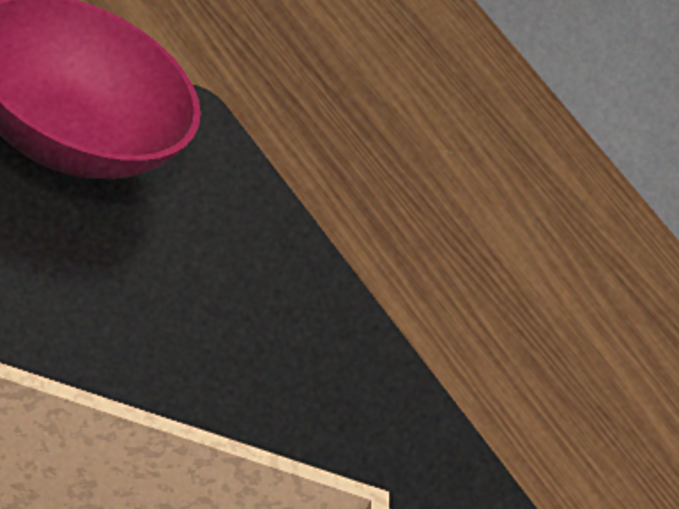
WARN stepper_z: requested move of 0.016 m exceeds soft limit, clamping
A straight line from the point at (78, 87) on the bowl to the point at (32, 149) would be 0.08 m long.
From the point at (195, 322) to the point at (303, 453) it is 0.07 m.
